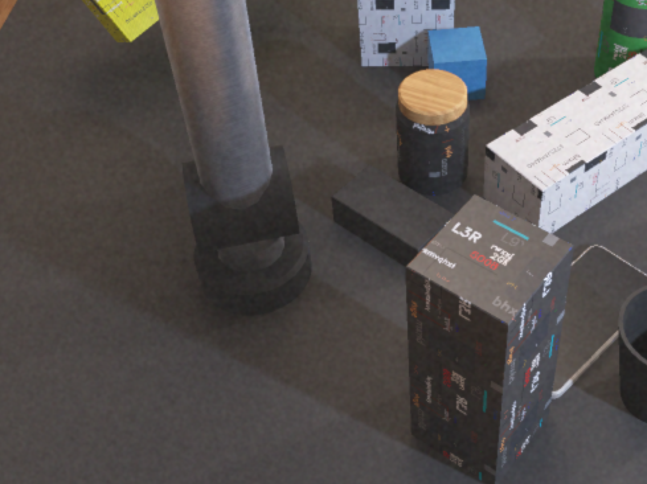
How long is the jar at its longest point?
about 111 millimeters

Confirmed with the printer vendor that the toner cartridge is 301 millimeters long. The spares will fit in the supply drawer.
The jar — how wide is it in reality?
about 60 millimeters

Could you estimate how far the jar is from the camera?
about 854 millimeters

